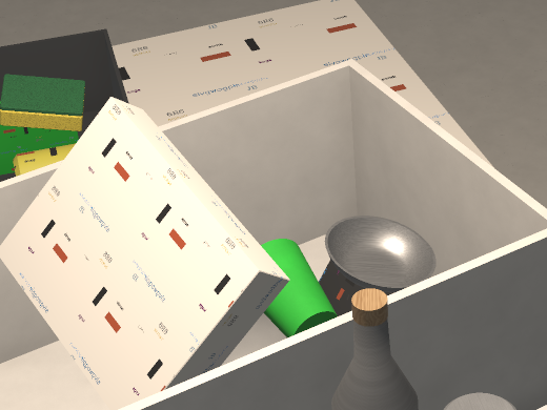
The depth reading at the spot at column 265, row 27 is 2.34 meters.
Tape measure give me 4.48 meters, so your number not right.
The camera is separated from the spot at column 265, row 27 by 4.48 meters.
